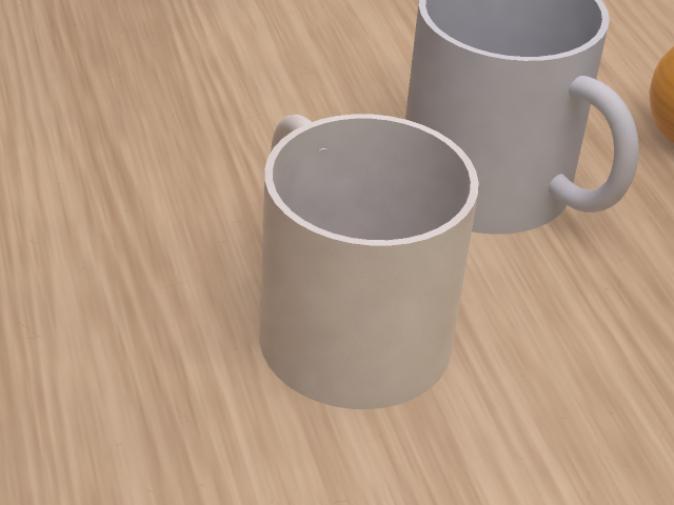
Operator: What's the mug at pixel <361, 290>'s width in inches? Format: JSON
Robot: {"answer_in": 3}
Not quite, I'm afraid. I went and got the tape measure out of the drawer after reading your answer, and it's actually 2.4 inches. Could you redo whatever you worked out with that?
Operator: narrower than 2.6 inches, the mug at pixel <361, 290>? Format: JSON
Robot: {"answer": true}
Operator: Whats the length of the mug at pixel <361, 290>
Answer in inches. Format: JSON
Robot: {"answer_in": 3.6}
